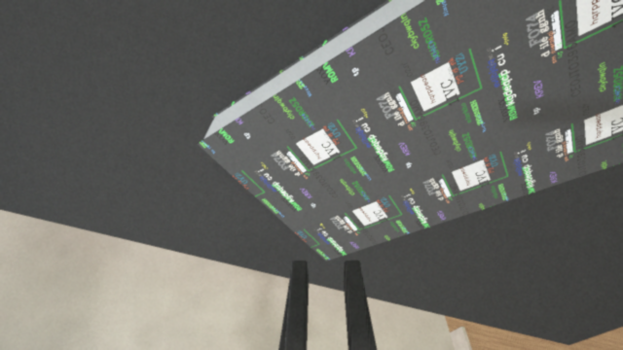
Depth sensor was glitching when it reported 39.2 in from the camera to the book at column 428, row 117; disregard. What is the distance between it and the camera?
7 in

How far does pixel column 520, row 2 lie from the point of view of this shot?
5.4 in

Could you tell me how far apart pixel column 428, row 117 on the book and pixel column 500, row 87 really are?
1.6 in

